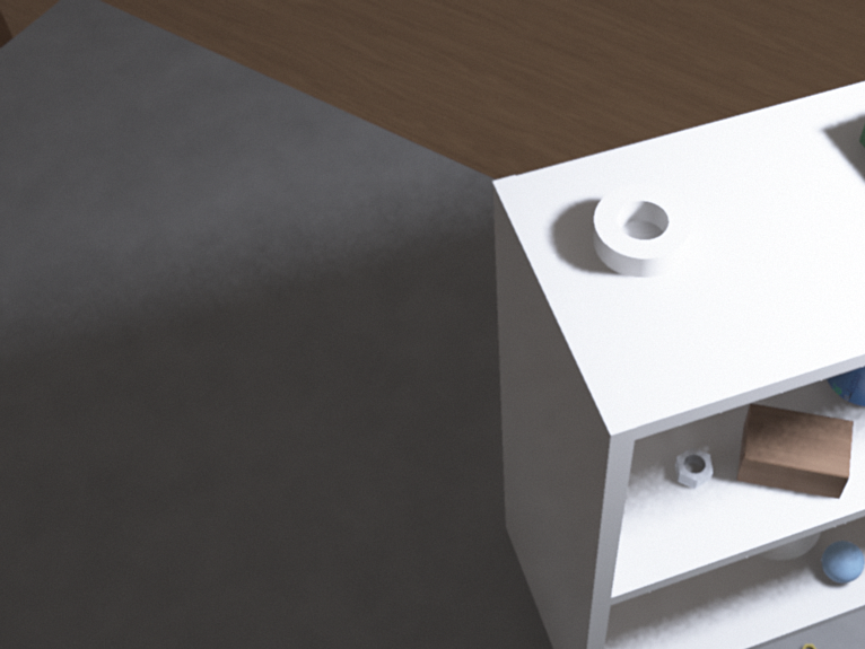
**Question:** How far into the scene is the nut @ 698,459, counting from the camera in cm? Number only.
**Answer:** 93

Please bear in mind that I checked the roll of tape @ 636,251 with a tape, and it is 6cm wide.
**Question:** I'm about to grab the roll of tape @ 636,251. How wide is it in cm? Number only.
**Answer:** 6

